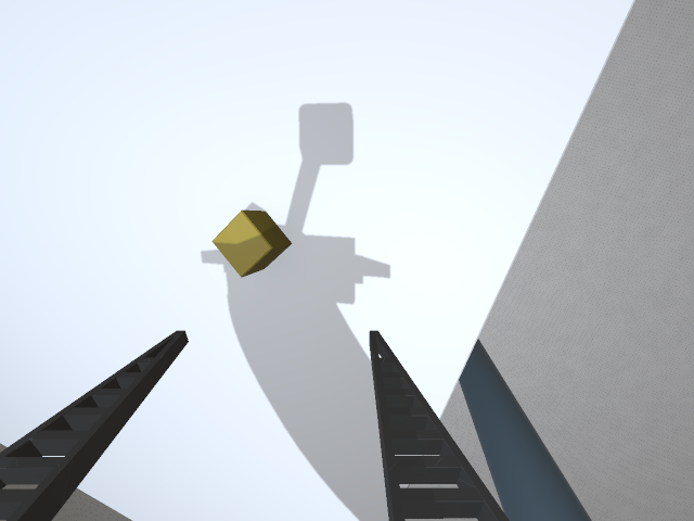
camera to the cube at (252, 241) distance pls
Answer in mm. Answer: around 229 mm
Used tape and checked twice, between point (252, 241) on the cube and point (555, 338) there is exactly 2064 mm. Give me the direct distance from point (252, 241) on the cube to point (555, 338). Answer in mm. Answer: 2064 mm
